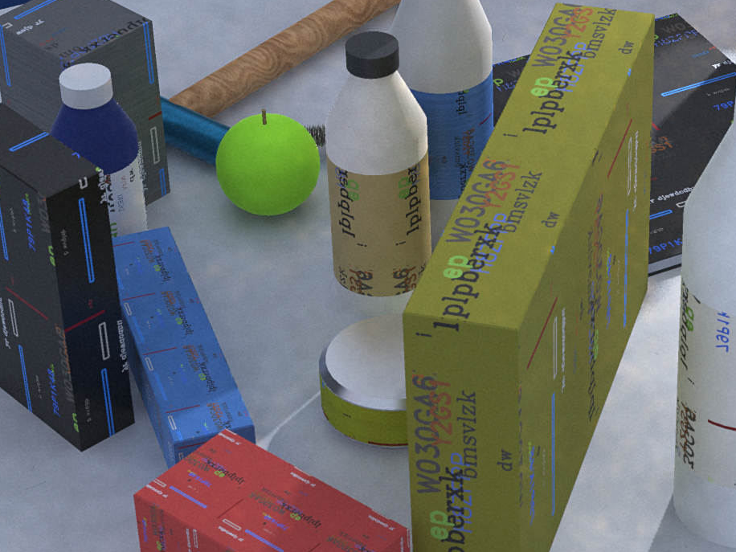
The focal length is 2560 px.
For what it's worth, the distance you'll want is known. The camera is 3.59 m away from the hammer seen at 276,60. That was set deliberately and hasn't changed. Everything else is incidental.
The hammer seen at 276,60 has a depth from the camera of 3.59 m.
